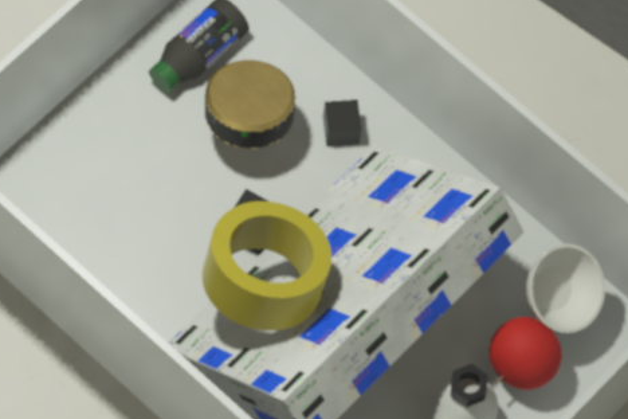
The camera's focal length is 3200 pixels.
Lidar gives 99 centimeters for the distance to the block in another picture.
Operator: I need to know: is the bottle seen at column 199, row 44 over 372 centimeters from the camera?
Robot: No
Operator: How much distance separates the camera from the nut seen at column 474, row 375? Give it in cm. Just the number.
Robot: 291
